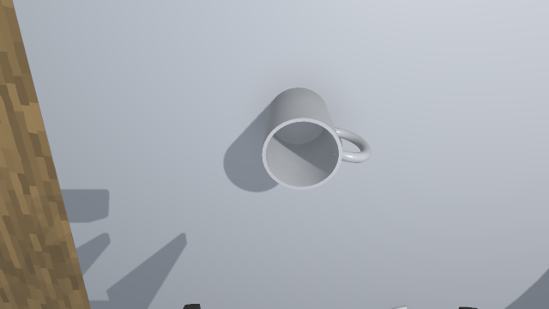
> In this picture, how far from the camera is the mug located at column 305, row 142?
around 36.5 centimeters
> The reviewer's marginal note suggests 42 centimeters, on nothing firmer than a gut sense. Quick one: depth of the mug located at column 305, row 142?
around 36.5 centimeters
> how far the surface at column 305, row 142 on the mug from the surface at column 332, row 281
around 22.9 centimeters
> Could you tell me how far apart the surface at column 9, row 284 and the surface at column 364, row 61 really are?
around 231.4 centimeters
